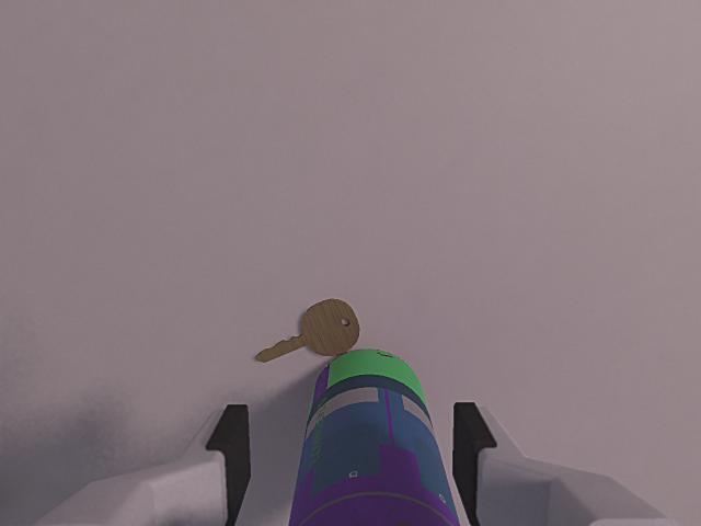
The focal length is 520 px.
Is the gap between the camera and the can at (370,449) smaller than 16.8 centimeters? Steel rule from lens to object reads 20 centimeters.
No.

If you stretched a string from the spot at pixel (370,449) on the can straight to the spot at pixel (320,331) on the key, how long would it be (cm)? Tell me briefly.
Straight line: 11.1 centimeters.

